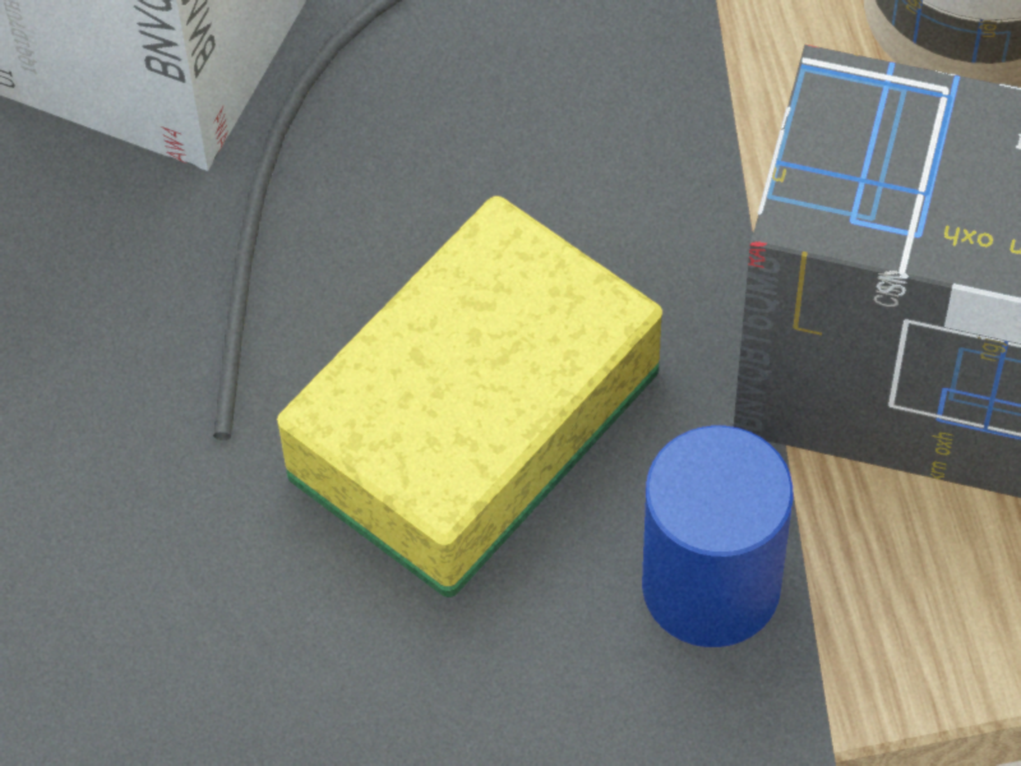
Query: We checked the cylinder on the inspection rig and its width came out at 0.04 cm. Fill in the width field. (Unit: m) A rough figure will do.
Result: About 0.04 metres, going by the photo. Is 0.04 cm a typo?
